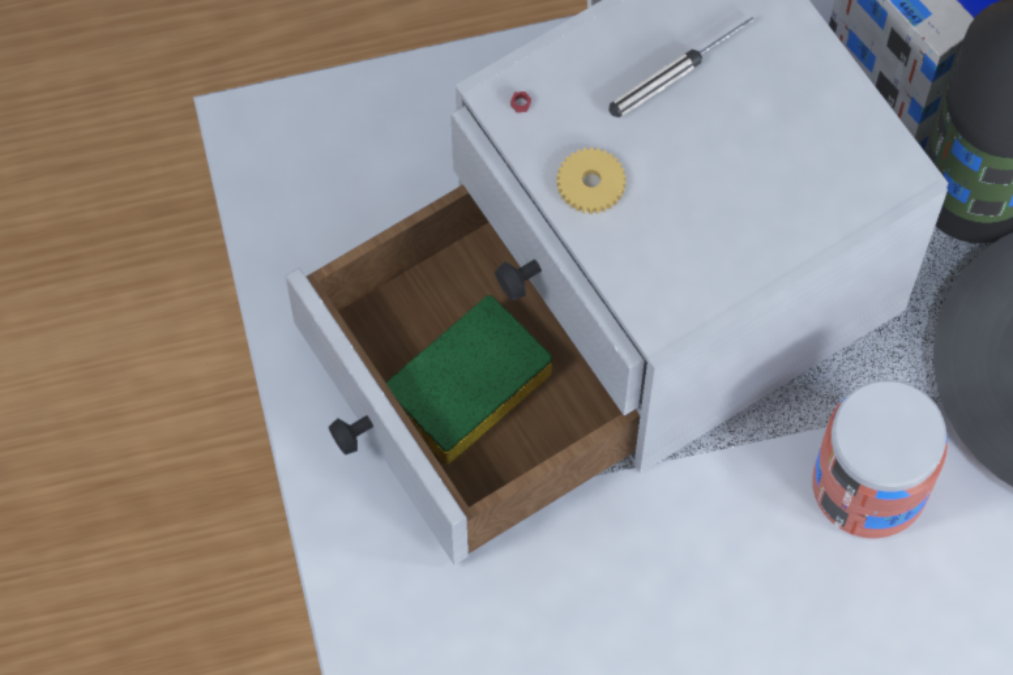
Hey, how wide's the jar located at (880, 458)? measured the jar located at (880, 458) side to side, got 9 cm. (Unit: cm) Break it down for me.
True size = 9.0 cm (from the question)
Answer: 9.0 cm
